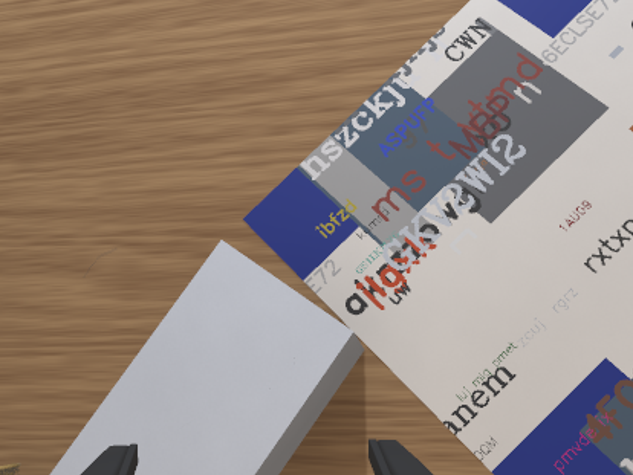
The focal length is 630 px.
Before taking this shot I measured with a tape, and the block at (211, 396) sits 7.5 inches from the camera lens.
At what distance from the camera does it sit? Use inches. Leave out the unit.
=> 7.5
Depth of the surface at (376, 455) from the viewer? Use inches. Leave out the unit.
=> 5
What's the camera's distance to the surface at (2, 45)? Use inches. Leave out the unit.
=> 12.2
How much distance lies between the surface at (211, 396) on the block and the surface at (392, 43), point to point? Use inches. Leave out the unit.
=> 6.8
